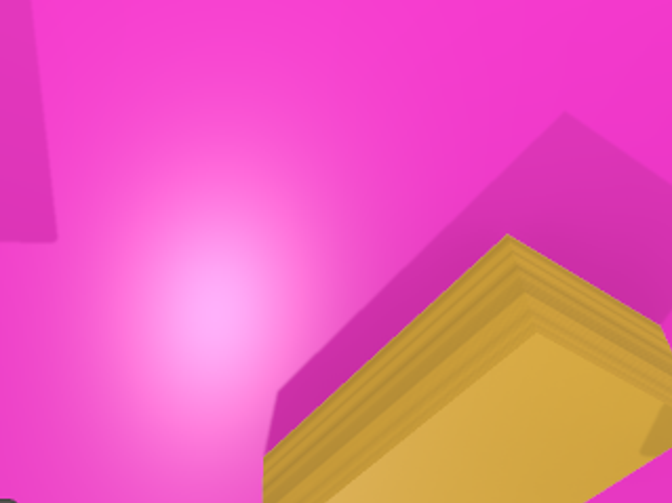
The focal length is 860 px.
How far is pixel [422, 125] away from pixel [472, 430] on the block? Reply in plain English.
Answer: 1.7 inches
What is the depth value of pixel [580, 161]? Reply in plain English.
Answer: Estimated at 4.5 inches.
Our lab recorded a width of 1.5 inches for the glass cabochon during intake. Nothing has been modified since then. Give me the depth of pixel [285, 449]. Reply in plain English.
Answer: Its depth is about 5.8 inches.
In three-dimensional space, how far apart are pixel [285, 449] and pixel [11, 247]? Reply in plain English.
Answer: ~2.3 inches
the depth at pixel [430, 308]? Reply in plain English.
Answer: It's roughly 5.1 inches from the lens.
